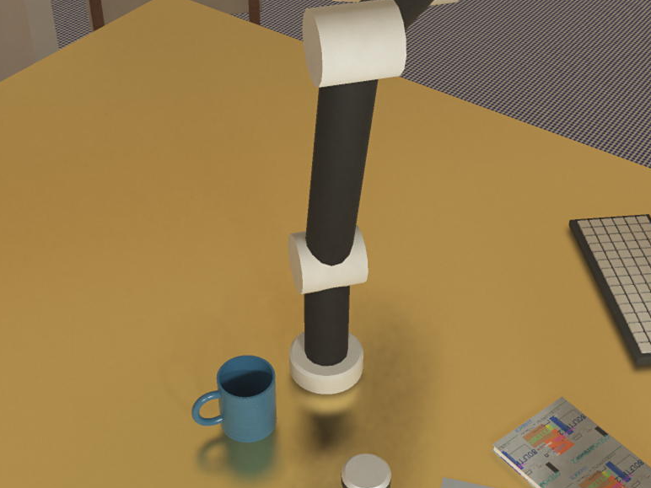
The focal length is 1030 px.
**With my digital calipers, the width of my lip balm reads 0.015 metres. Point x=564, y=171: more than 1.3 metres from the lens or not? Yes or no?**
yes

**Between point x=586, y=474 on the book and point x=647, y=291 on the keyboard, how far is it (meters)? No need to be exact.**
0.3

